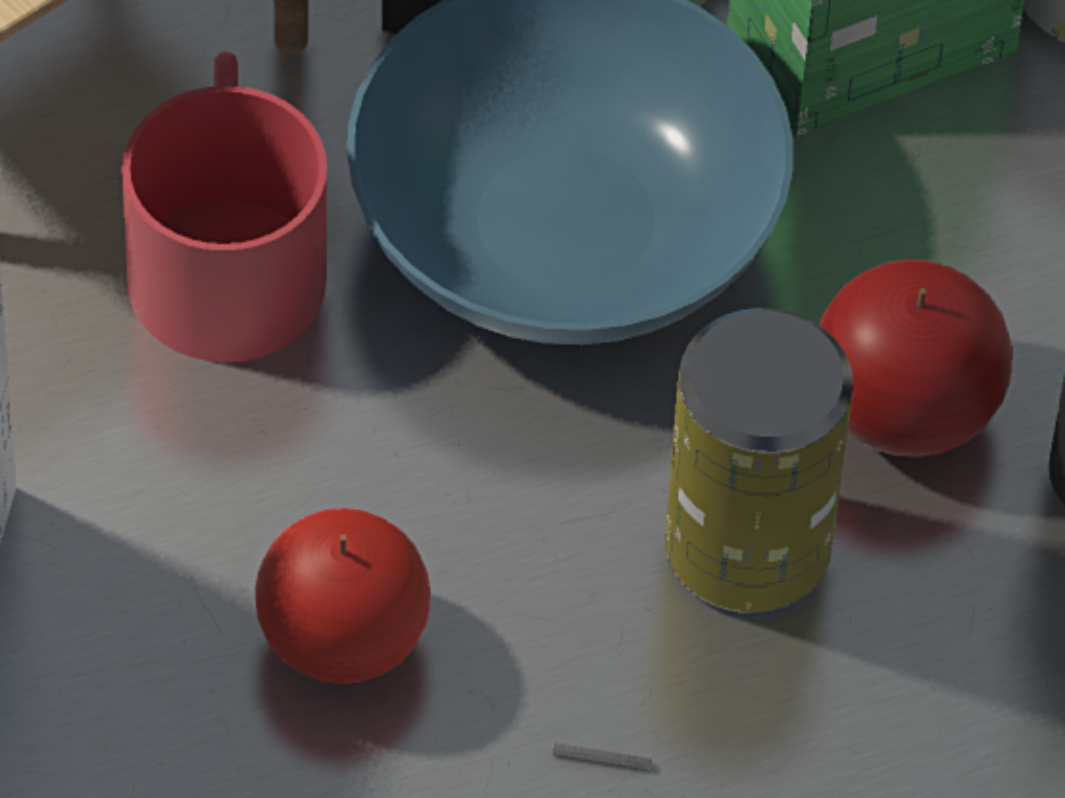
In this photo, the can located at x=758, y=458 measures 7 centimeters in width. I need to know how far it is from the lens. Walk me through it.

Physical size ≈ 7.0 cm (your figure)
Edge pixels: (673, 449), (841, 470)
Size in the image = √((841 - 673)² + (470 - 449)²) = 169 px
Focal length ≈ 5980 px
Depth = focal length · physical size / size in the image = 5980 · 7.0 / 169 = 247.7 cm
